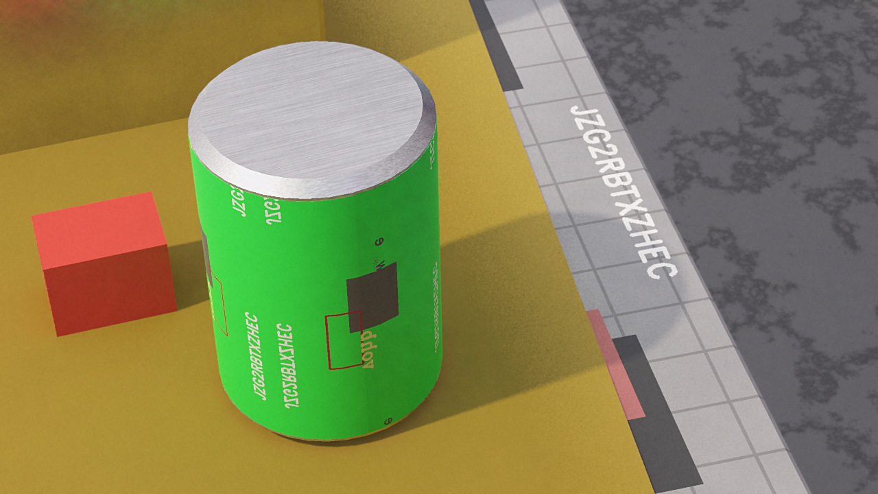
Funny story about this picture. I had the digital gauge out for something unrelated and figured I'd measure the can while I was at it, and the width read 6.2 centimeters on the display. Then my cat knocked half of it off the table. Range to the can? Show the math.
Physical size = 6.2 cm (as stated)
Opposite edges: (202, 244), (439, 238)
Apparent size = √((439 - 202)² + (244 - 238)²) = 237 px
Focal length ≈ 1950 px
Distance from the camera = focal length · physical size / apparent size = 1950 · 6.2 / 237 = 51.0 cm
